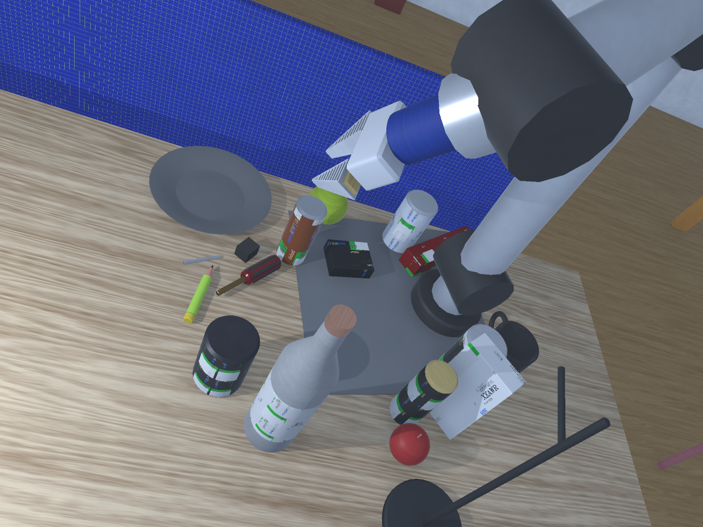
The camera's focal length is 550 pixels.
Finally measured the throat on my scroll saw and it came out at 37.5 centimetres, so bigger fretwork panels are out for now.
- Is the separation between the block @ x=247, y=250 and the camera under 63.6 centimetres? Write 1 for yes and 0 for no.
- 0
